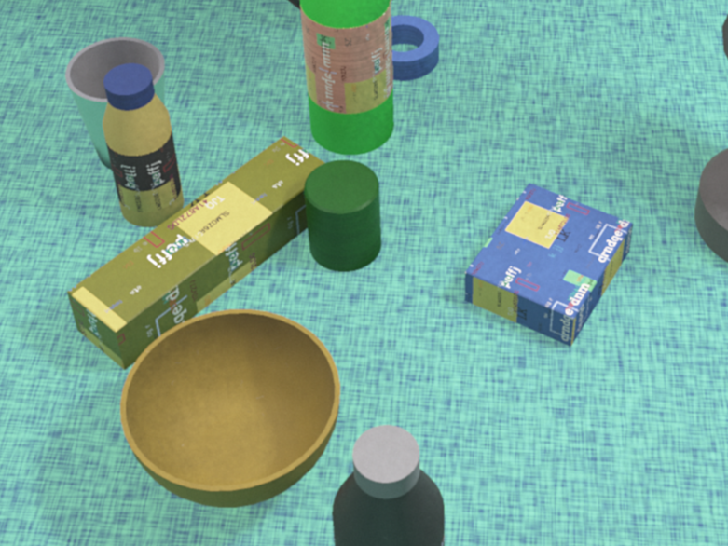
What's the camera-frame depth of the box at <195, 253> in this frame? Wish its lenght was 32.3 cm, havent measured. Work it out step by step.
Real span ≈ 18.6 cm
Edges: (87, 337), (317, 158)
Span in pixels = √((317 − 87)² + (337 − 158)²) = 291 px
Focal length ≈ 1410 px
Distance from the camera = focal length × real span / span in pixels = 1410 × 18.6 / 291 = 90.1 cm
